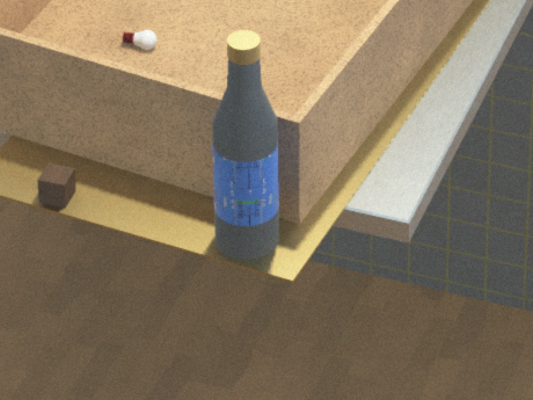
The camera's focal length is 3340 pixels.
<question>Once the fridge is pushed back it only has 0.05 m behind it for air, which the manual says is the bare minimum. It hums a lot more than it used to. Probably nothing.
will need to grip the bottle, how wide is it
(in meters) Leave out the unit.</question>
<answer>0.06</answer>
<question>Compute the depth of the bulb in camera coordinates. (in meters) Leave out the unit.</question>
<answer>3.37</answer>
